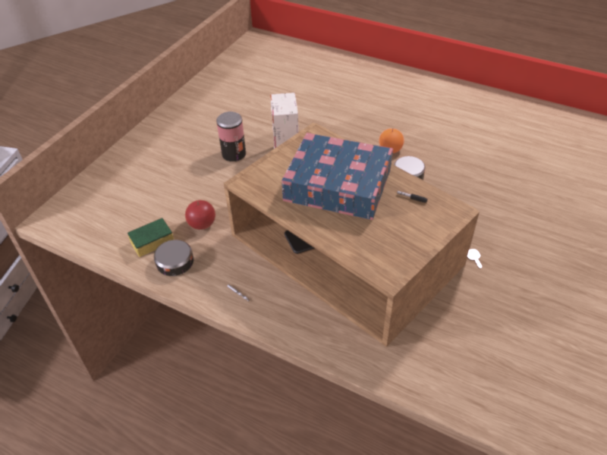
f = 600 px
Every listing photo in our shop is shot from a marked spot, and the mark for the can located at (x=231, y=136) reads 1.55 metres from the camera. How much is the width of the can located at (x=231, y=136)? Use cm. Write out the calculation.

Distance from the camera ≈ 155.0 cm (as stated)
Opposite edges: (219, 138), (243, 134)
Size in the image = sqrt((243 - 219)^2 + (138 - 134)^2) = 24 px
True size = distance from the camera * size in the image / focal length = 155.0 * 24 / 600 = 6.2 cm
